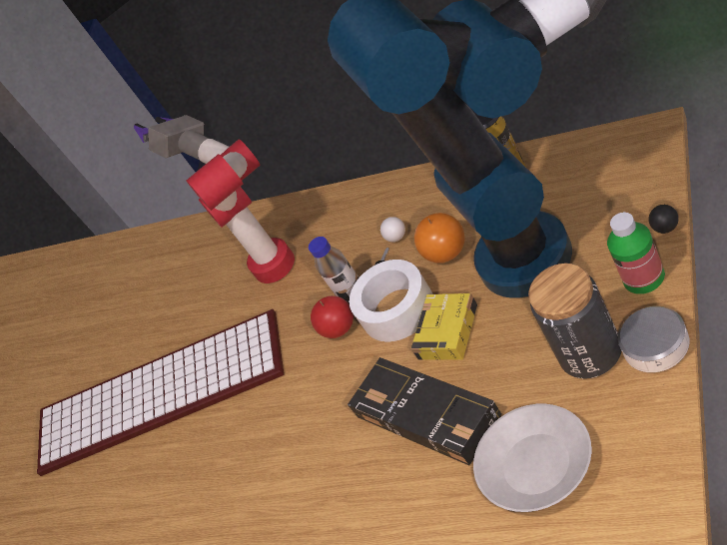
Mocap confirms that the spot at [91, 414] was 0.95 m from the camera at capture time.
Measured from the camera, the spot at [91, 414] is 0.95 m away.
